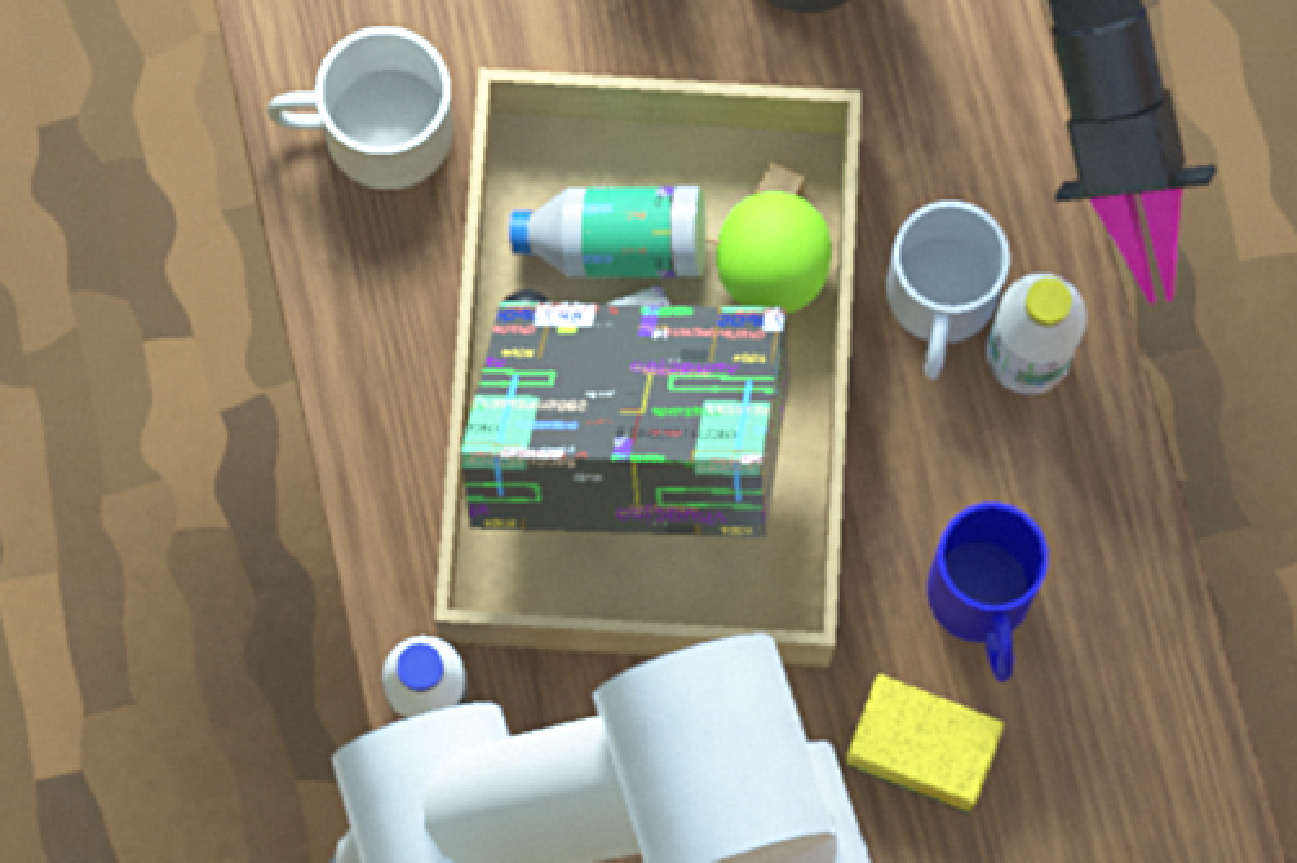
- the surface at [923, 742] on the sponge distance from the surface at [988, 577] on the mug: 0.13 metres
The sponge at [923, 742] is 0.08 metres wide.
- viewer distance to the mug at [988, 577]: 2.42 metres
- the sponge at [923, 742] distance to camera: 2.35 metres
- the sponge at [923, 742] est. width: 0.08 metres
